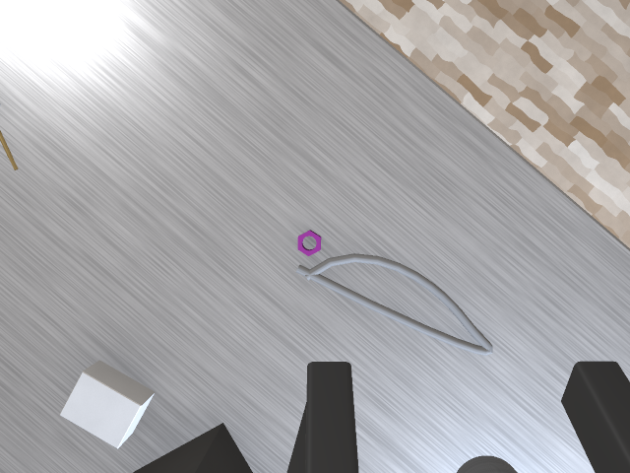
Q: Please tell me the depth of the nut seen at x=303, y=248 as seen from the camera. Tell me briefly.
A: Somewhere near 37.6 cm.
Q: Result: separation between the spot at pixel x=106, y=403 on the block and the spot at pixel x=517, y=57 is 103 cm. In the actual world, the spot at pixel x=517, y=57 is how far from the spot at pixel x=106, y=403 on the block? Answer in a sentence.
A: You said it's 103 cm.
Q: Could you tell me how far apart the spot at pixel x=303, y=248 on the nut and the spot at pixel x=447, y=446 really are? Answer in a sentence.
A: It comes to 17.9 cm.
